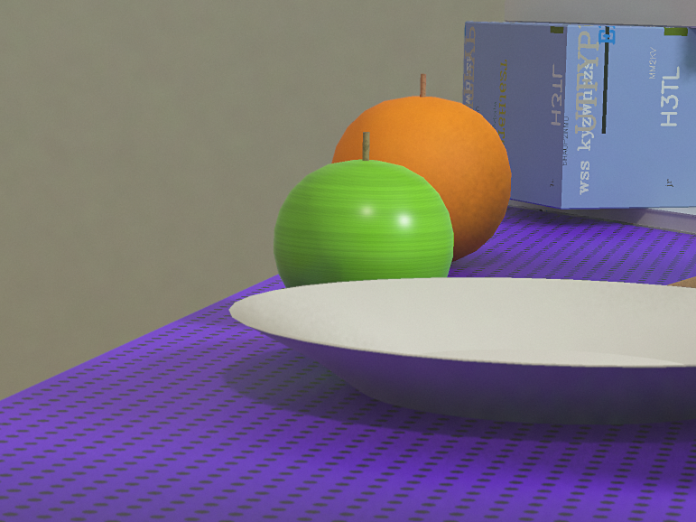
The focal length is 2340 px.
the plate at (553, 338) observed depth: 30.5 in
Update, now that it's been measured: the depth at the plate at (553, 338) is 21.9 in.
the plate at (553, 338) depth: 21.9 in
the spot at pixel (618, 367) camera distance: 17.4 in
